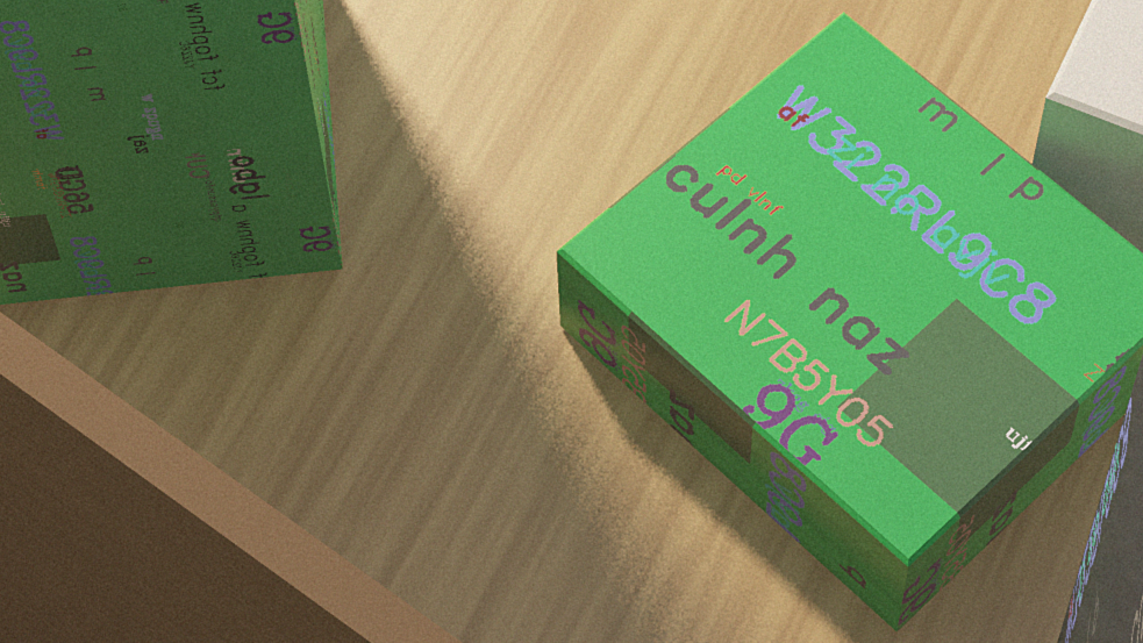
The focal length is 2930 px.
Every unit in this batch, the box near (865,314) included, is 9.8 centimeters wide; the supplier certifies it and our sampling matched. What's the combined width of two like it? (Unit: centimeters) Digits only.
19.6

